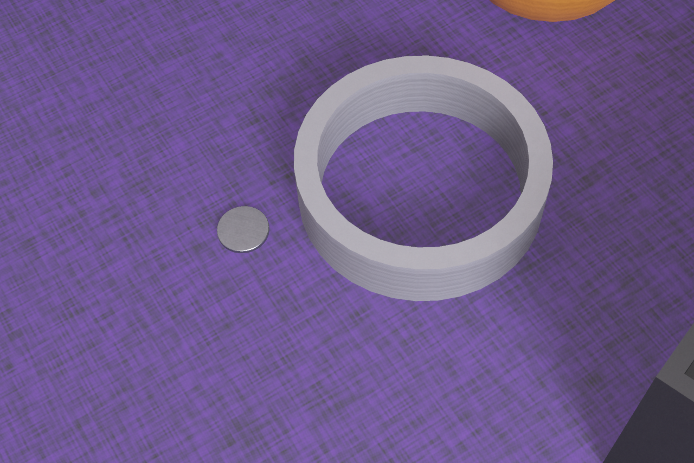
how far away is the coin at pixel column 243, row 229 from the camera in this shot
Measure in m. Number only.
0.372
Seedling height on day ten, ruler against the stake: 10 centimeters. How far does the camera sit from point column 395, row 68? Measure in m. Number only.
0.381
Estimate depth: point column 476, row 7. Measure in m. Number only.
0.427
